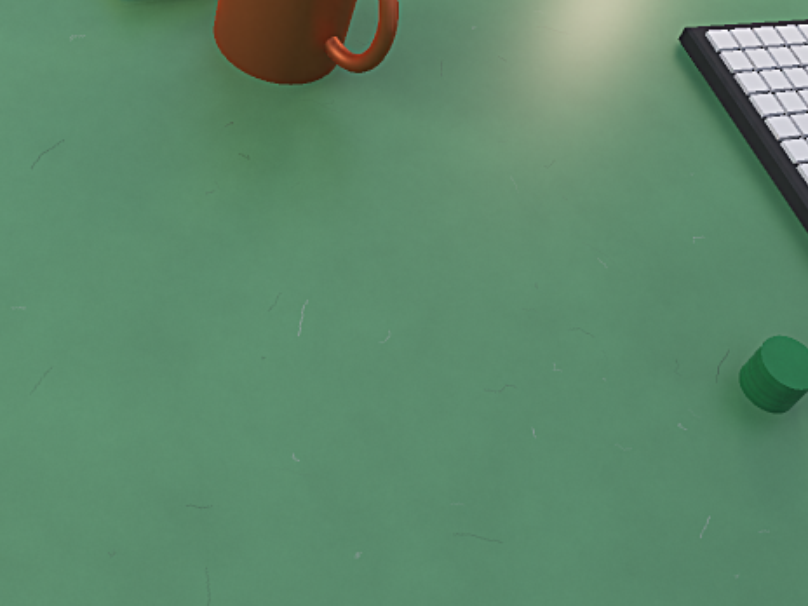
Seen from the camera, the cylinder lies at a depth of 58.4 centimeters.
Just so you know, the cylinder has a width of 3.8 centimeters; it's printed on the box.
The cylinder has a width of 3.8 centimeters.
